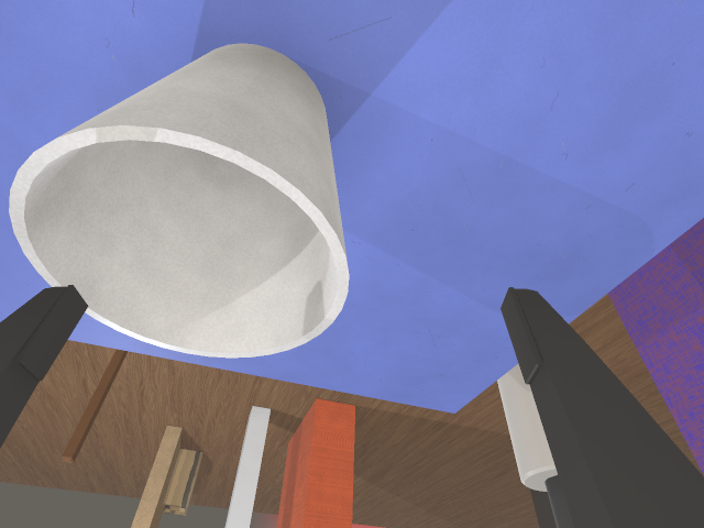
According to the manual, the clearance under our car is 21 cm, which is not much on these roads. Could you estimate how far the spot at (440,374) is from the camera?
30.8 cm

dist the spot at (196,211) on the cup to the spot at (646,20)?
17.3 cm

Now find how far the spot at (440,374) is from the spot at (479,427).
227.2 cm

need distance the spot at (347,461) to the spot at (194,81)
209.8 cm

